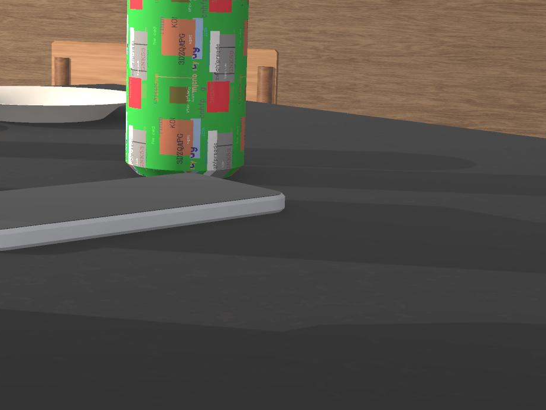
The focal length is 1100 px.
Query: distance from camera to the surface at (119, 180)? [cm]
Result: About 52.3 centimeters.
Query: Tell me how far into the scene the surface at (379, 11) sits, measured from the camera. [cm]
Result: About 282.5 centimeters.
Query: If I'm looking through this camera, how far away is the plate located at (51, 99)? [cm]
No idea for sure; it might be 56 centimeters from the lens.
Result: About 92 centimeters.
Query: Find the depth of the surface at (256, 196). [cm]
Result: About 49.3 centimeters.
